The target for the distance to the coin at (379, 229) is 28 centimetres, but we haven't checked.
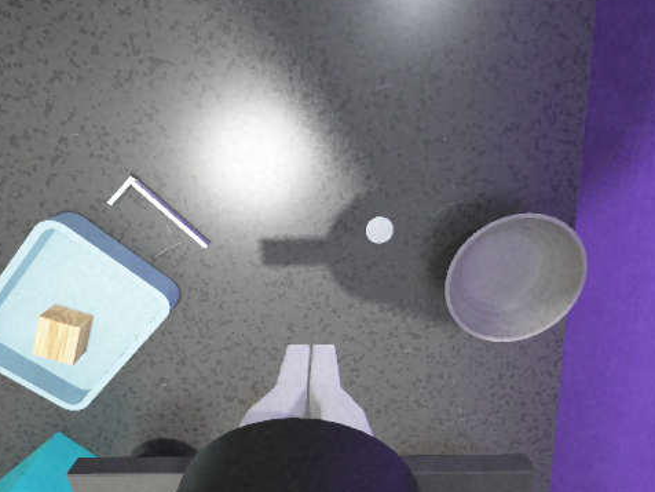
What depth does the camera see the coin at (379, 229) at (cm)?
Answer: 26
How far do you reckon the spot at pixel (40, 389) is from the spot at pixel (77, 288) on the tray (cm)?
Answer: 8.6
